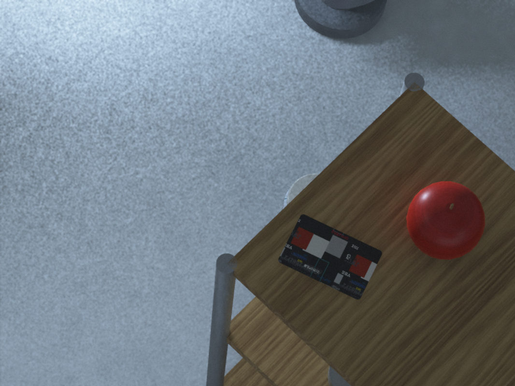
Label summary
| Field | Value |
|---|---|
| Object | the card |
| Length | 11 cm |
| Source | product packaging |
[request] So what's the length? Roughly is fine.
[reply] 11 cm
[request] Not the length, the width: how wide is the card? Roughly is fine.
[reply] ~7 cm
